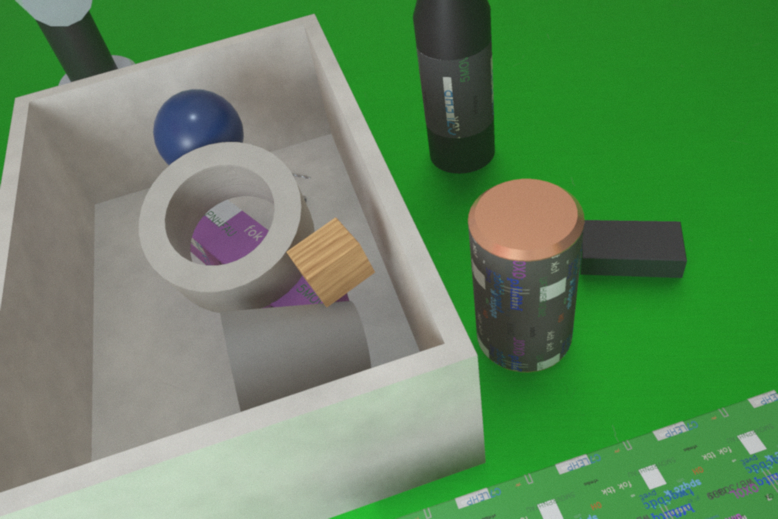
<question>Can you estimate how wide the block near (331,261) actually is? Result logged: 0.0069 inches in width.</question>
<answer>It looks closer to 1.5 inches, so I'd double-check that 0.0069 inches.</answer>
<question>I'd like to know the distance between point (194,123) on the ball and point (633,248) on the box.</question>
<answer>13 inches</answer>
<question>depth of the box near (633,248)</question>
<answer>19.3 inches</answer>
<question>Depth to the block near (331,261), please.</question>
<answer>16 inches</answer>
